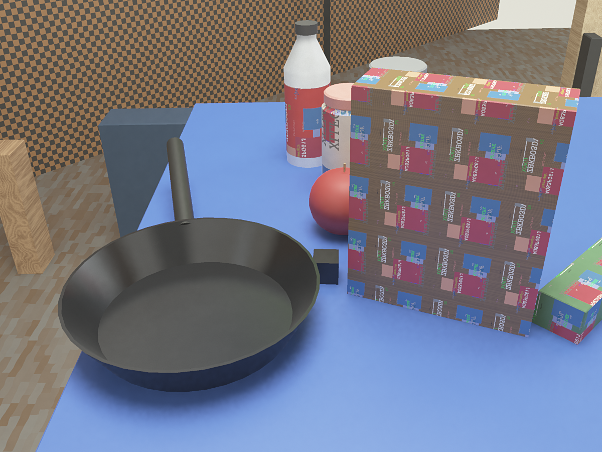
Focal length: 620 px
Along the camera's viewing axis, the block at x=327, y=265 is 25.2in out.
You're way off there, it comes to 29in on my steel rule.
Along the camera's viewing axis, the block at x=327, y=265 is 29in out.
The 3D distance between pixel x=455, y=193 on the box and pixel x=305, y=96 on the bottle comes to 16.5in.
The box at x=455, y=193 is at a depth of 24.2in.
